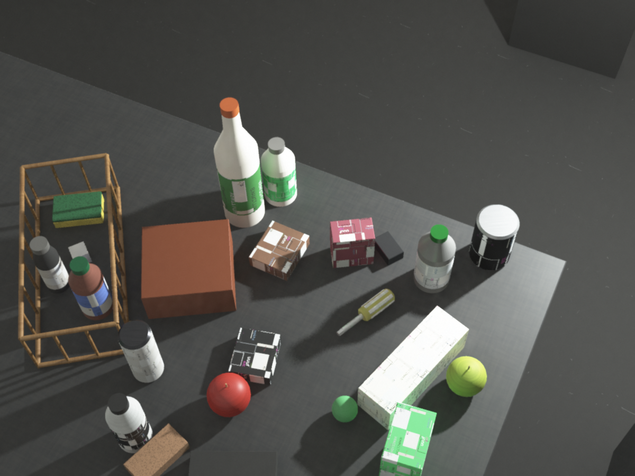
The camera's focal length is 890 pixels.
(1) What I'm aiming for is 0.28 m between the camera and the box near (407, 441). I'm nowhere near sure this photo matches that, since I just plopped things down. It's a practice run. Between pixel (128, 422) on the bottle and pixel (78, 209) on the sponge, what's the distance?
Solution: About 0.49 m
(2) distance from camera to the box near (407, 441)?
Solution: About 1.28 m
